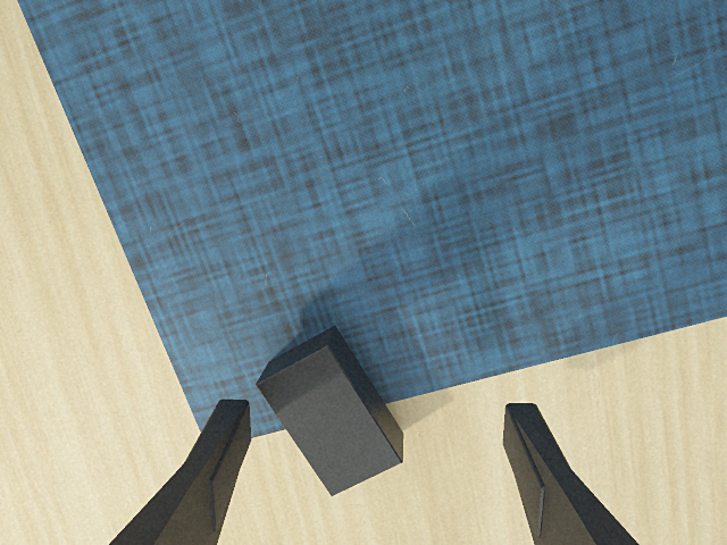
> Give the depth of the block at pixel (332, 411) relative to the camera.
About 0.182 m.
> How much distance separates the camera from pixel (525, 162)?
About 0.177 m.
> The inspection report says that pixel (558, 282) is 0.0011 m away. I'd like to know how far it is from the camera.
About 0.185 m, going by the photo. Is 0.0011 m a typo?
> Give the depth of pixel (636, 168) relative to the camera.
About 0.175 m.
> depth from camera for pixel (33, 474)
About 0.221 m.
